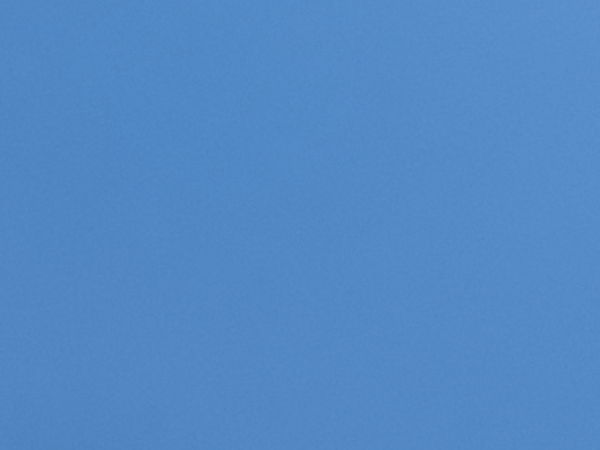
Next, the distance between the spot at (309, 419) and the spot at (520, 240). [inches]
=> 1.5 inches.
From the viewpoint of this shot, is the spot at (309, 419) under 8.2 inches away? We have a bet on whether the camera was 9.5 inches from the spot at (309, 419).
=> Yes.
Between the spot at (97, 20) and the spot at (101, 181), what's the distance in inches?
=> 0.8 inches.
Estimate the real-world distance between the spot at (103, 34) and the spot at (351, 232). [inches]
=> 1.6 inches.
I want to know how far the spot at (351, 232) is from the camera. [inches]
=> 5.5 inches.
